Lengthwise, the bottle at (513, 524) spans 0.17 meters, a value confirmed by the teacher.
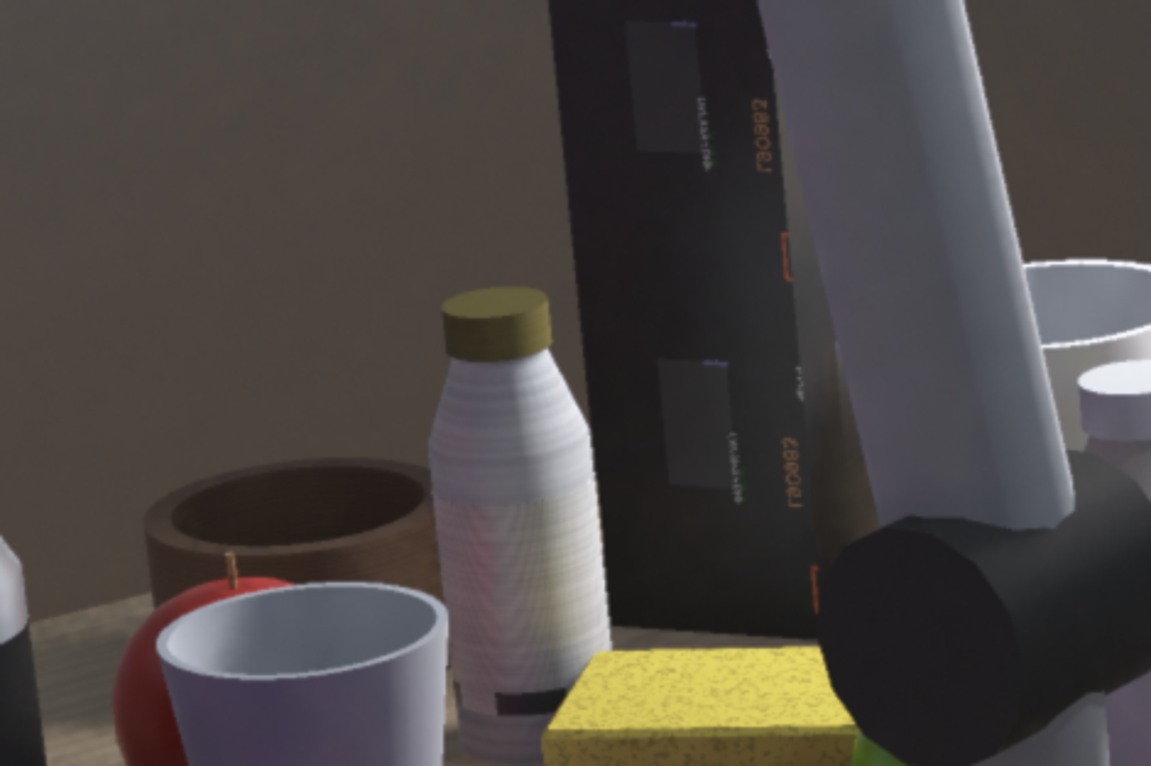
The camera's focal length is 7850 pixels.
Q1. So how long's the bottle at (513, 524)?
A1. 0.17 meters

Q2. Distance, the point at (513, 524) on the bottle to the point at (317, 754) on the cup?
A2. about 0.19 meters

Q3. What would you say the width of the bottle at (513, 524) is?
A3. about 0.06 meters

